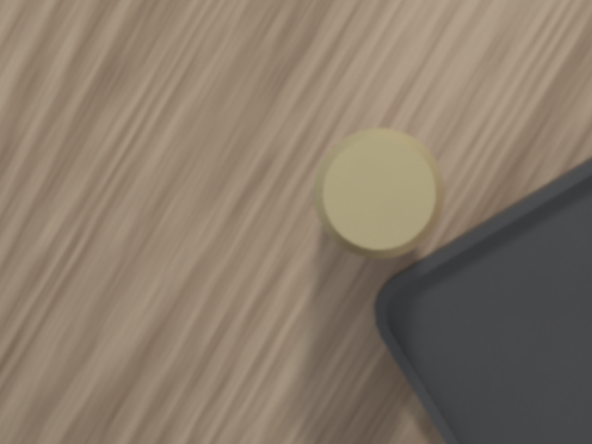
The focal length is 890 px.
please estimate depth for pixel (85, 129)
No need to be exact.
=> About 50 cm.
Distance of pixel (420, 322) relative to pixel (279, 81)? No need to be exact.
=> Straight line: 15 cm.
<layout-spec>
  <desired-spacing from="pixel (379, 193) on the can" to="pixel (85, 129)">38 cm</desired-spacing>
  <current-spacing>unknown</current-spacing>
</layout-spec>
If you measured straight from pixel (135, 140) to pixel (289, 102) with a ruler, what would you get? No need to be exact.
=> Roughly 9 cm in a straight line.
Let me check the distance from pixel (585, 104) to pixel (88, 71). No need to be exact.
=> Just about 27 cm.
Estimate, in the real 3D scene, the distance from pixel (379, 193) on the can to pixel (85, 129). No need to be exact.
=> 21 cm or so.
